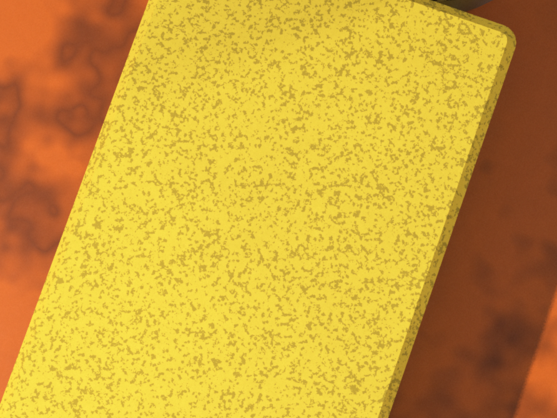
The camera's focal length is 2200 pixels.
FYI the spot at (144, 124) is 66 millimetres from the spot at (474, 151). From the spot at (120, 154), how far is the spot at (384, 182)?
around 53 millimetres
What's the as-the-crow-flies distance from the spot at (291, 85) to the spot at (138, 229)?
around 42 millimetres
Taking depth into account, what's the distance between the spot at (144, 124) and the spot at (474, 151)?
66 millimetres
